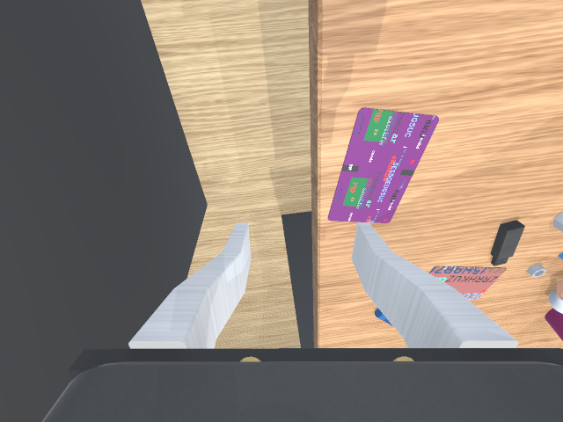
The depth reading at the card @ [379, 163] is 6.6 inches.
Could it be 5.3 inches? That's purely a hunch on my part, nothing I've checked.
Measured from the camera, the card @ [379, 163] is 6.6 inches away.
